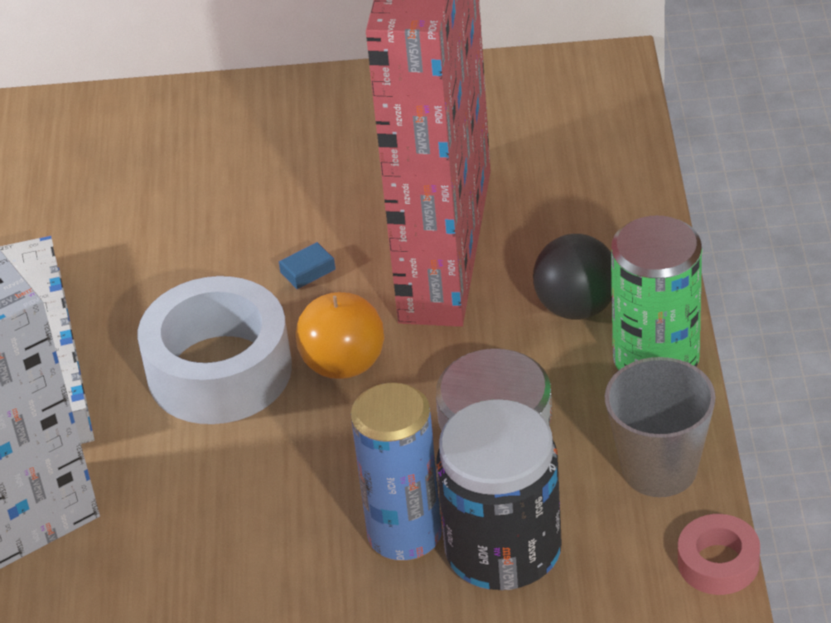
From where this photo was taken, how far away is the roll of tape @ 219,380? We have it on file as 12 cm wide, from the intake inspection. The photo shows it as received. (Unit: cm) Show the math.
True span ≈ 12.0 cm (as stated)
Edge pixels: (144, 365), (287, 334)
Span in the image = √((287 - 144)² + (365 - 334)²) = 146 px
Focal length ≈ 2260 px
Depth = focal length · true span / span in the image = 2260 · 12.0 / 146 = 185.8 cm
